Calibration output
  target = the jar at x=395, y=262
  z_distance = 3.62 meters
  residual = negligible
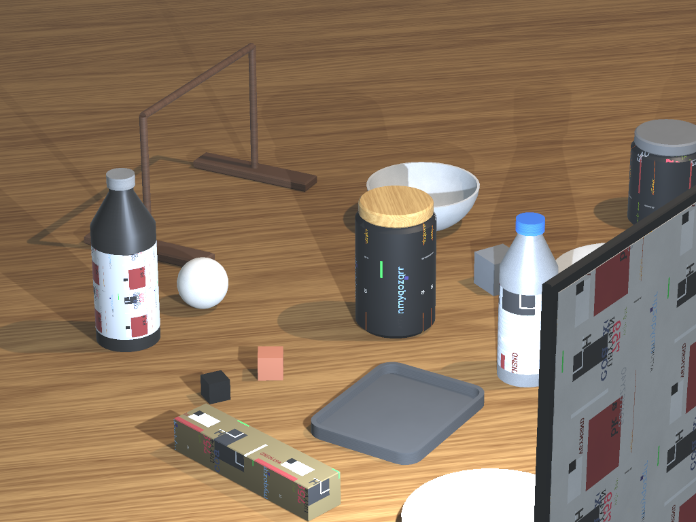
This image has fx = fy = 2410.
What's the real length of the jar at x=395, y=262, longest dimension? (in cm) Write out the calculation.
Depth = 362.0 cm (from the question)
Edges: (395, 185), (395, 338)
Span in the image = 338 - 185 = 153 px
True span = depth * span in the image / focal length = 362.0 * 153 / 2410 = 23.0 cm
